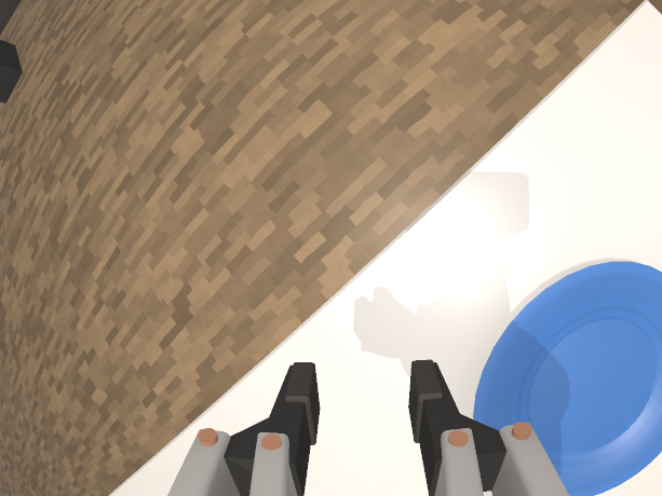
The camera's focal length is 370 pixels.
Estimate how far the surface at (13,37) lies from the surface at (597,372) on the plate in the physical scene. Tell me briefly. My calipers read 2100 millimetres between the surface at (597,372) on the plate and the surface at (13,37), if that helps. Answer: According to the information above, 2100 millimetres.
